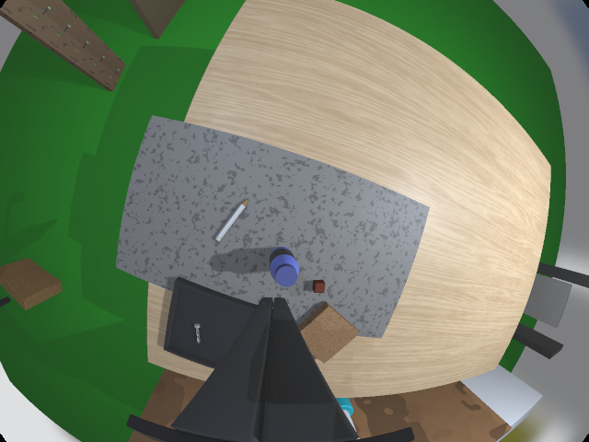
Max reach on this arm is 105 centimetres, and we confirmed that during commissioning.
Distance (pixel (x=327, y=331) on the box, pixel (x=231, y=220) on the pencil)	27 centimetres
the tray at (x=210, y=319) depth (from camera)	39 centimetres
